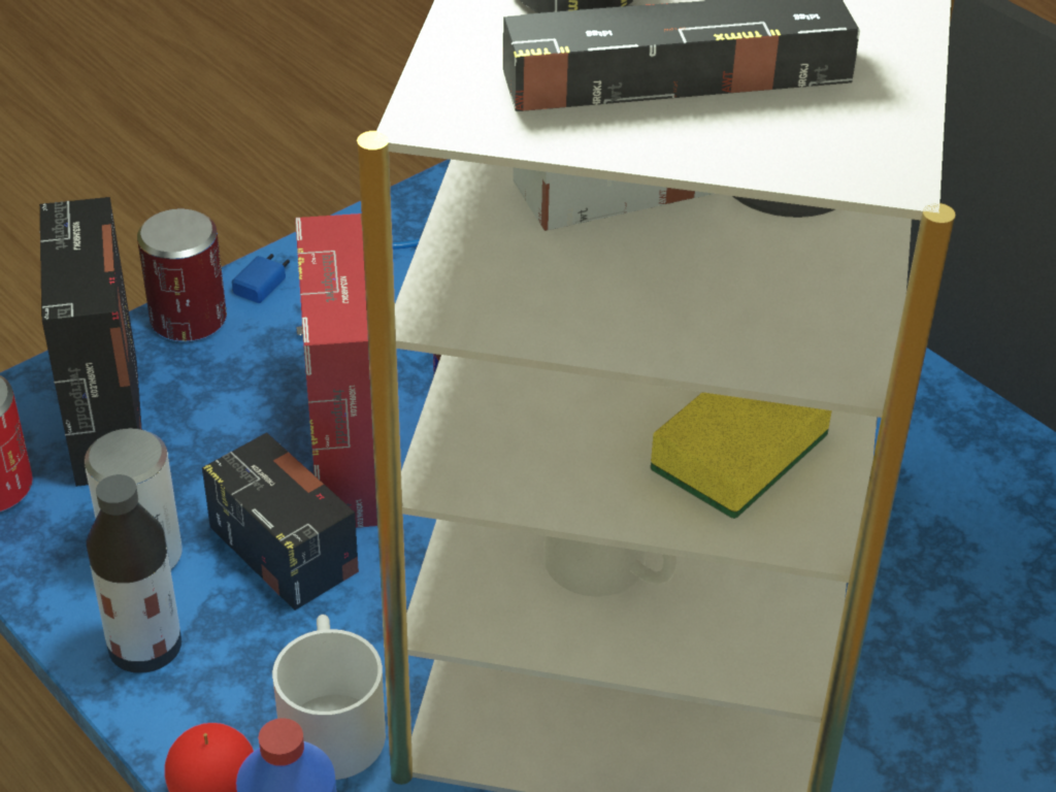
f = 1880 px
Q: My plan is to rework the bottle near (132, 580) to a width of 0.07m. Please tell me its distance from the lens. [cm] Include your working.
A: Real span: about 5.8 cm
Edges: (93, 580), (169, 566)
Span in pixels = sqrt((169 - 93)^2 + (580 - 566)^2) = 77 px
Depth = focal length * real span / span in pixels = 1880 * 5.8 / 77 = 141.6 cm
